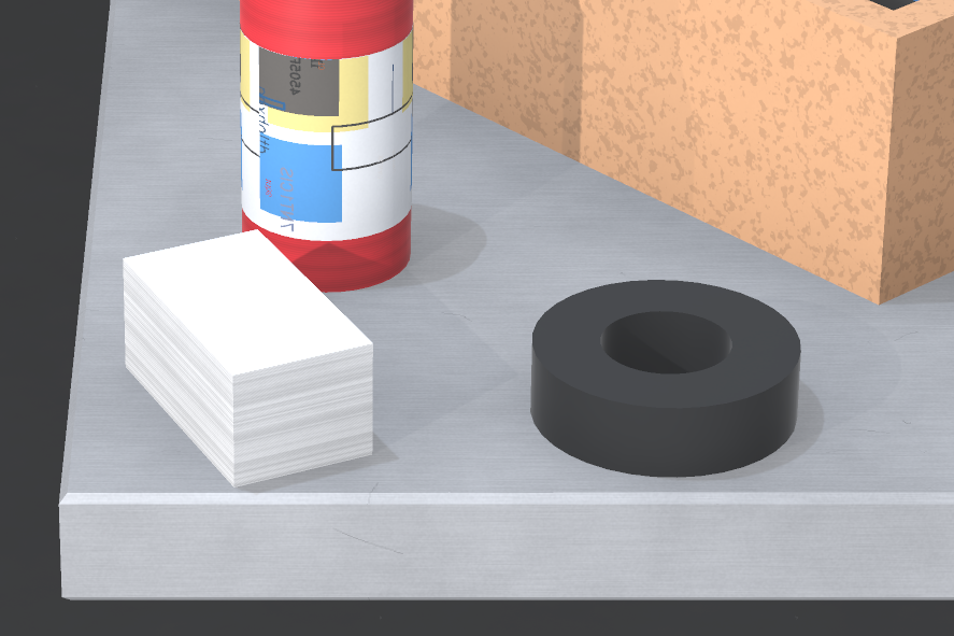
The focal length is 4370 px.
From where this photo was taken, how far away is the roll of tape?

1049 millimetres.

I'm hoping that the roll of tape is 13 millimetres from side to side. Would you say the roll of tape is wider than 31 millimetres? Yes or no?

Yes.

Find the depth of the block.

1035 millimetres.

